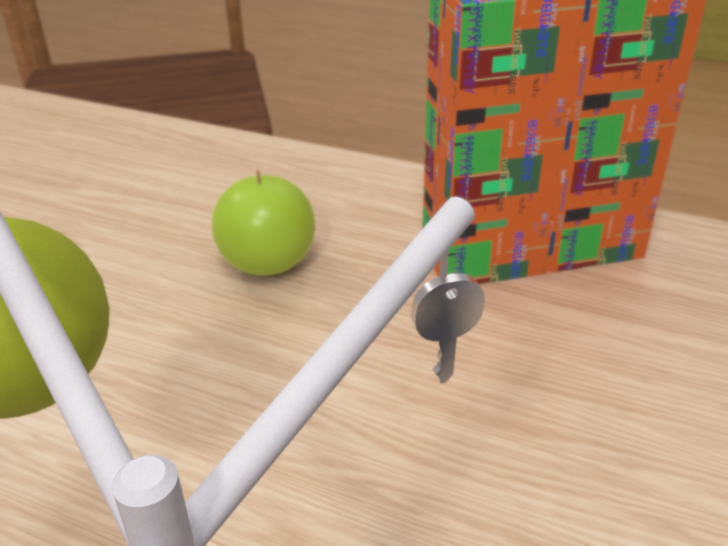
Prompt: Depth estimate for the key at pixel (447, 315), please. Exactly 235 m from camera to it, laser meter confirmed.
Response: It looks closer to 235 millimetres, so I'd double-check that 235 m.

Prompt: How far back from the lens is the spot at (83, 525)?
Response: 397 millimetres

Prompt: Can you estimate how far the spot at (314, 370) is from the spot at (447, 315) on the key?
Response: 63 millimetres

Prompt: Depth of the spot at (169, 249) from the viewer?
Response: 600 millimetres

